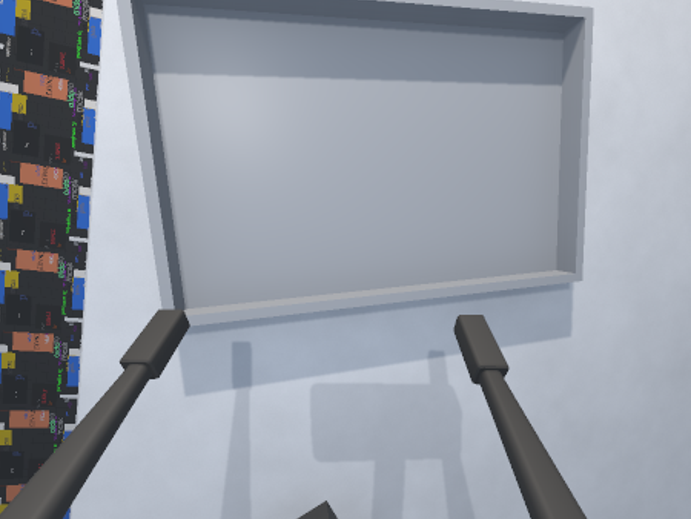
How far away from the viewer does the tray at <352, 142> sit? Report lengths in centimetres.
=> Around 17.9 centimetres
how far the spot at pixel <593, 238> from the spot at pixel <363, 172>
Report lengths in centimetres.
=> Around 18.1 centimetres
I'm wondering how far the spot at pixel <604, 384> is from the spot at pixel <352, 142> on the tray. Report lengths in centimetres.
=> Around 27.2 centimetres
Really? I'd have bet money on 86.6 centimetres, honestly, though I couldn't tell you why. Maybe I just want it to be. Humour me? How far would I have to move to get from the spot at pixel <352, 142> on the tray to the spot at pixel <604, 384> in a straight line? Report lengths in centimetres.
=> Around 27.2 centimetres
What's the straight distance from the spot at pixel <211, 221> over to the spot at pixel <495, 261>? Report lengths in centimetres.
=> Around 18.2 centimetres
